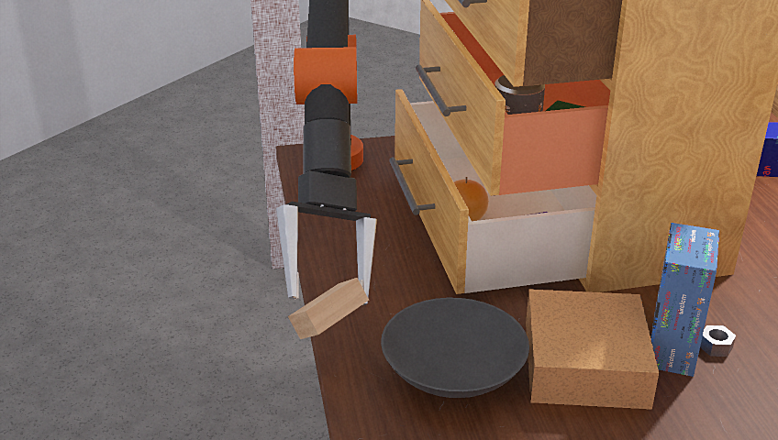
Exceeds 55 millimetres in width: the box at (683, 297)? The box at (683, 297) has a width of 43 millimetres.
No
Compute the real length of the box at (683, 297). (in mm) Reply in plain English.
135 millimetres.
